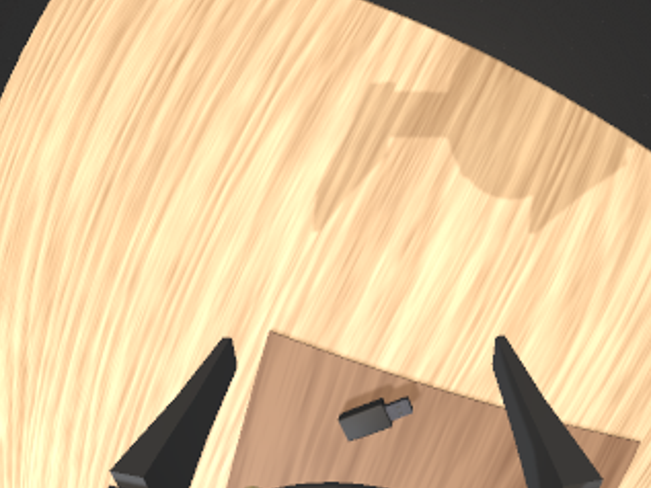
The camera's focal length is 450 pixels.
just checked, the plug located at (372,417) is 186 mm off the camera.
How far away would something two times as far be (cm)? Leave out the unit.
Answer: 37.2
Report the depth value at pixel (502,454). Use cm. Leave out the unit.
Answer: 18.5
